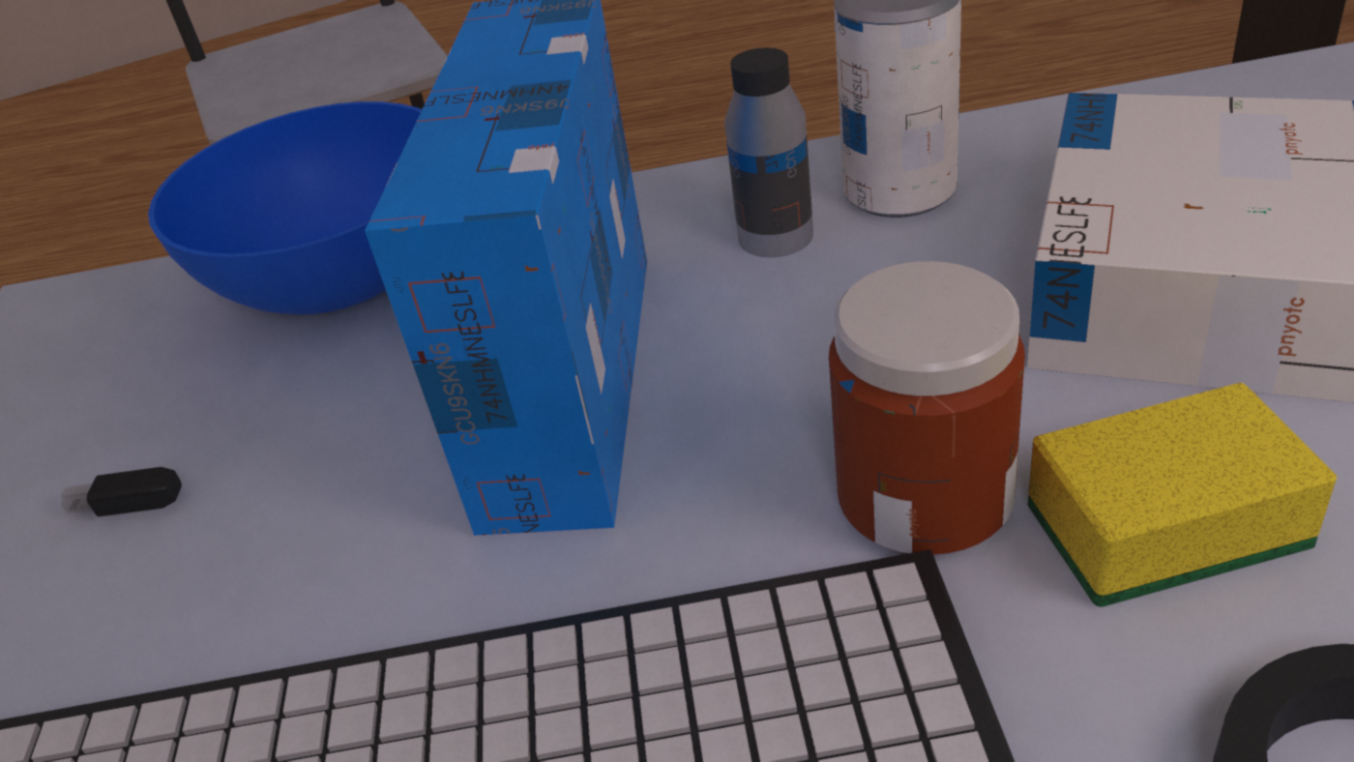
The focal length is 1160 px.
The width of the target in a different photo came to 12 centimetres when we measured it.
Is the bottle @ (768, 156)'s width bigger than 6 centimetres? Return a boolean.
False
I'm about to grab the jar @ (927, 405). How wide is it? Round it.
Roughly 7 centimetres.
